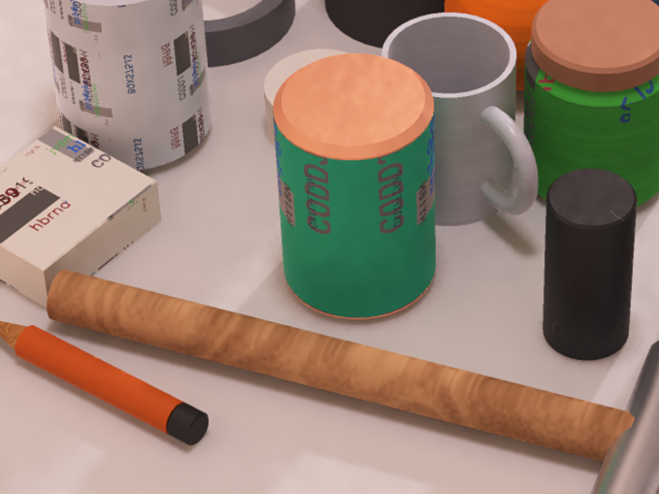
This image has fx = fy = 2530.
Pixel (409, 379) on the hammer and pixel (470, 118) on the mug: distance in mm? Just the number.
140

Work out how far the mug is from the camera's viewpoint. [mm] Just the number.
1214

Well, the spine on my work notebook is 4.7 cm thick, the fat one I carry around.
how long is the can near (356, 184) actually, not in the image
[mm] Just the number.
126

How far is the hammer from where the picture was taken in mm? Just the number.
1149

